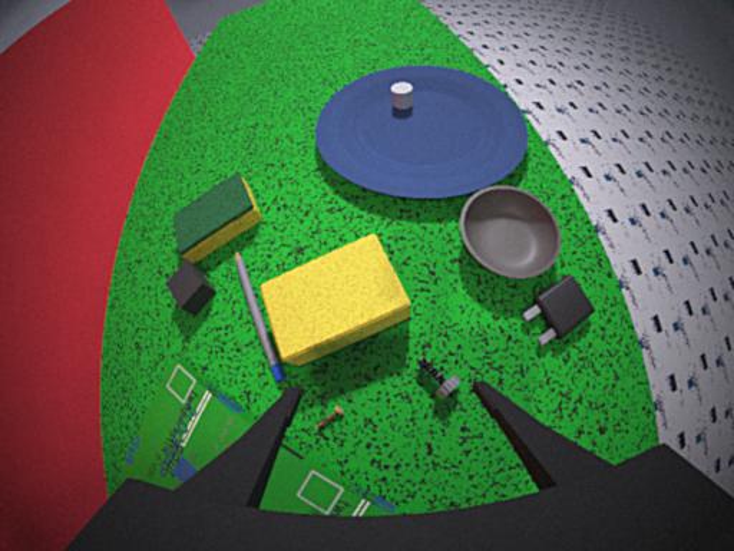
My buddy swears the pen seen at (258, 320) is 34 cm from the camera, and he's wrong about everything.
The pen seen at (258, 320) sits 24.3 cm from the camera.
